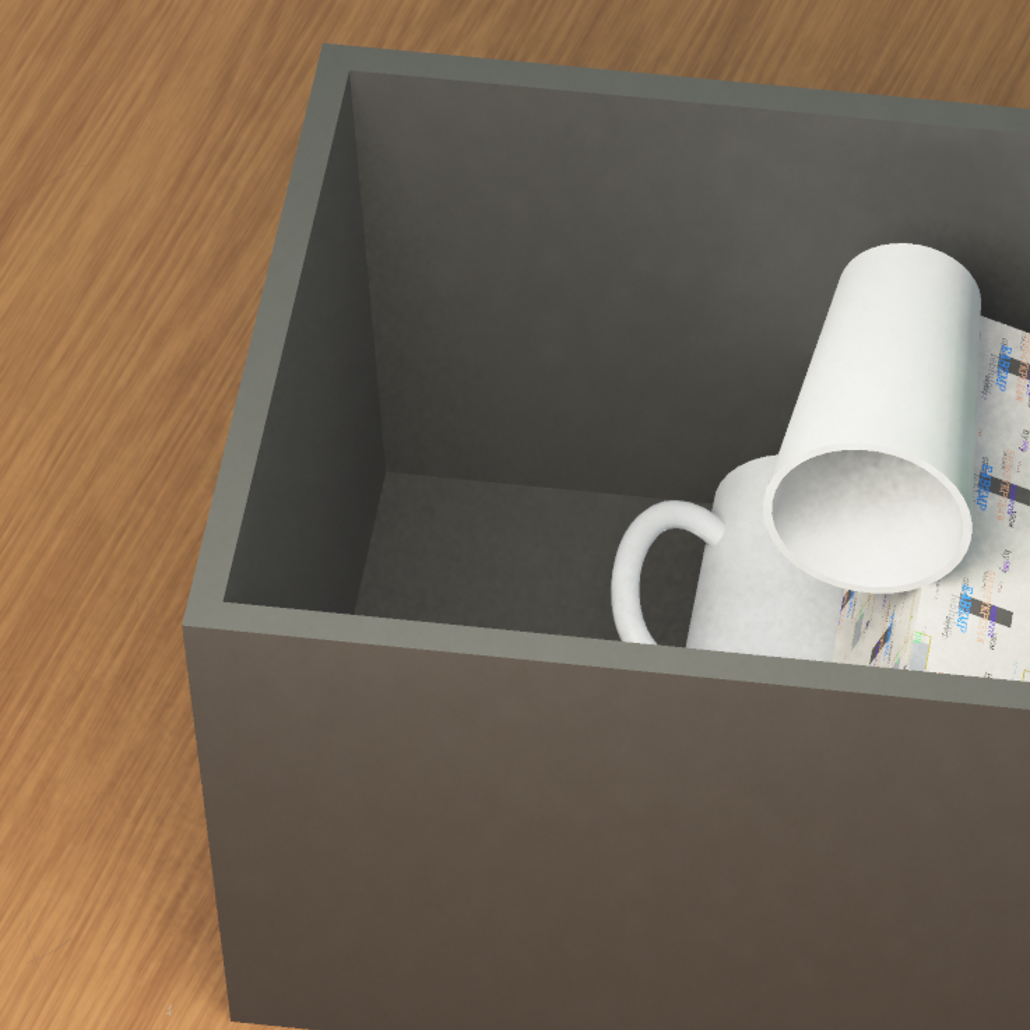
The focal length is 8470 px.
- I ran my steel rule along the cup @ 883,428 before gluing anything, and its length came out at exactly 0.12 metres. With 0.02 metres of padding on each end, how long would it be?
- 0.16 metres
